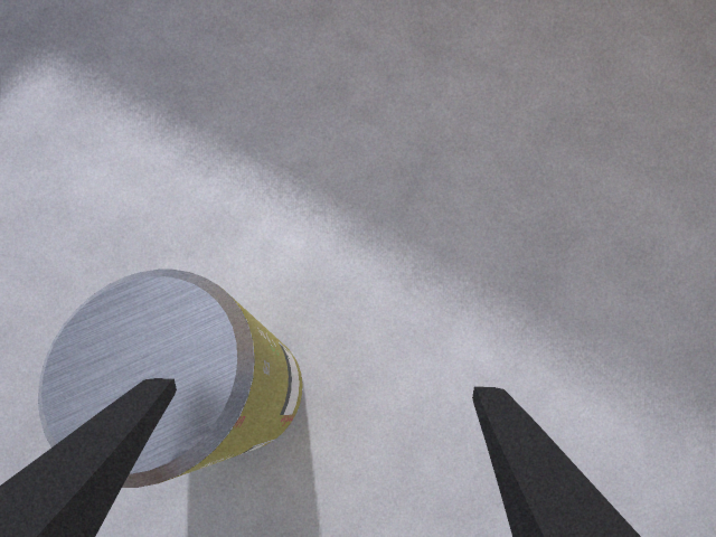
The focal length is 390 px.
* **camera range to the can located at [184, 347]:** 12.1 centimeters
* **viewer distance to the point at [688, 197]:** 27.8 centimeters
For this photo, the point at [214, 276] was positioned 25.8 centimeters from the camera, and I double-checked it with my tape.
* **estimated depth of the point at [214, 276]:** 25.8 centimeters
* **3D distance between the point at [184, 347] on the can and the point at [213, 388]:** 1.6 centimeters
